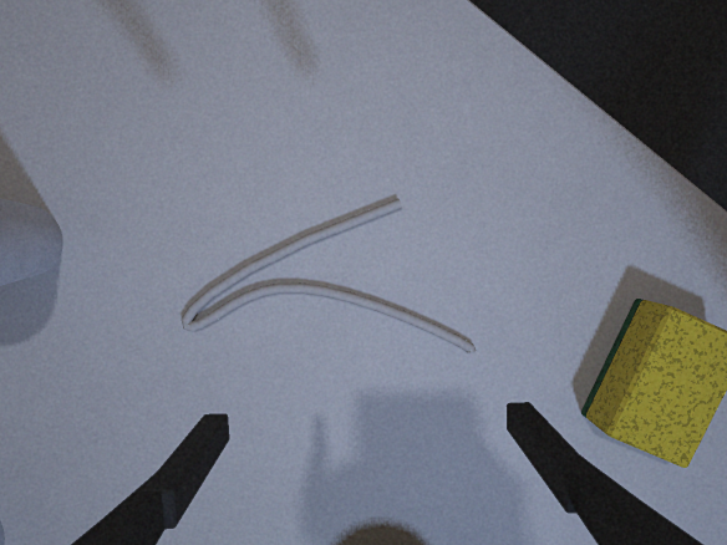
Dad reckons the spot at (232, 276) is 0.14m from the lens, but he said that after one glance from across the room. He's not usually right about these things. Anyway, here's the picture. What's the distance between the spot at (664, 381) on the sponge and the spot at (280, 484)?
Approximately 0.259m
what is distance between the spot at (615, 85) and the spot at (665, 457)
Approximately 0.878m
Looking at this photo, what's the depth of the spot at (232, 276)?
Approximately 0.31m
